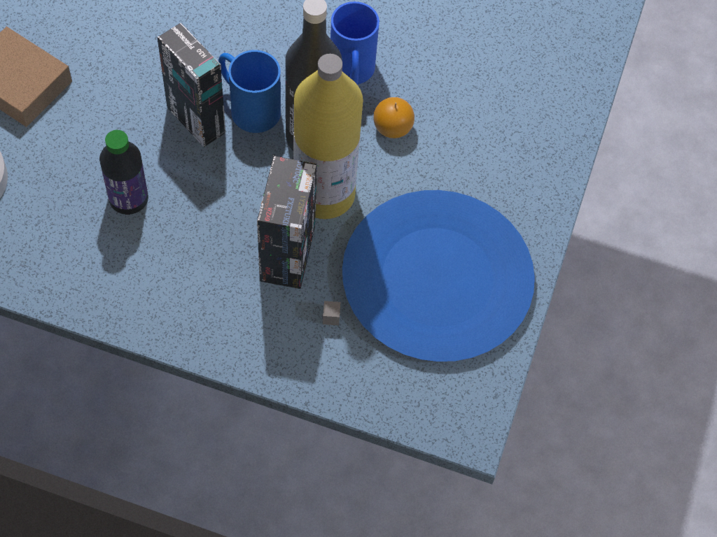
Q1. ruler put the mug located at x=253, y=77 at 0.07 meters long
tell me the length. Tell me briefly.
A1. The longest visible dimension of the mug located at x=253, y=77 is 0.07 meters.

